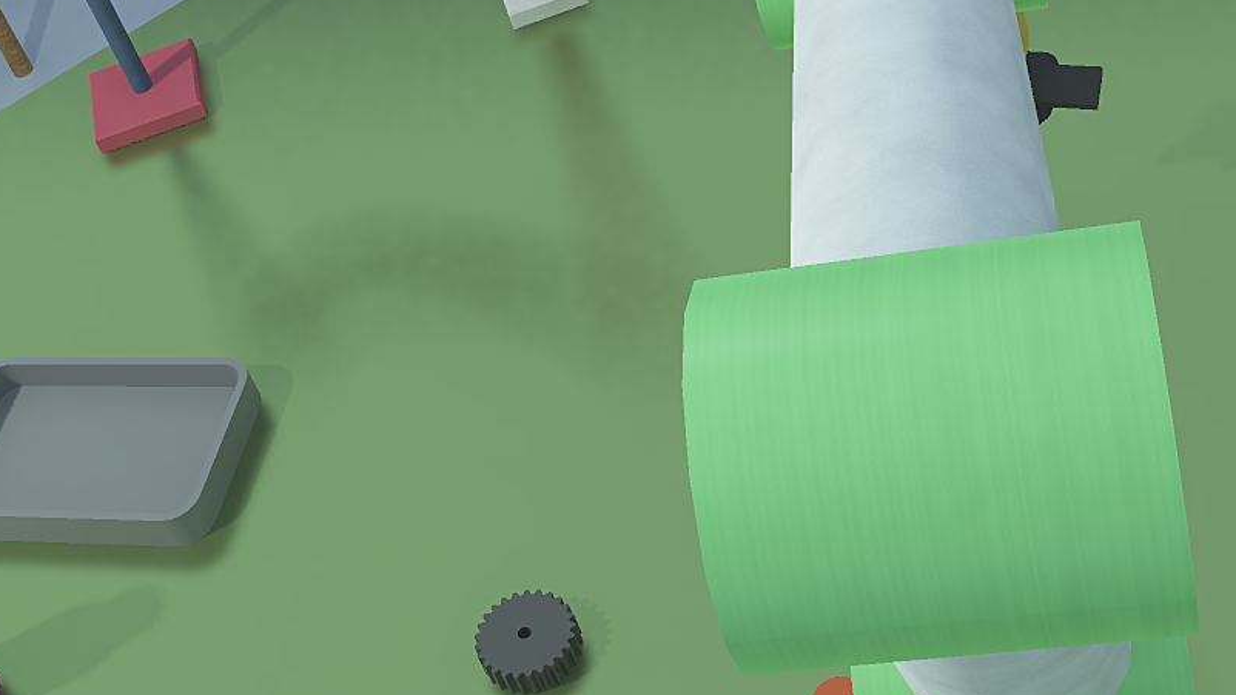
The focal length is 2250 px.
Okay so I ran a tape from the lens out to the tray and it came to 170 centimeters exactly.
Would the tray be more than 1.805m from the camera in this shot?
no

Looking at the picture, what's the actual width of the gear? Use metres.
approx. 0.066m

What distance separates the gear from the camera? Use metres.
approx. 1.441m

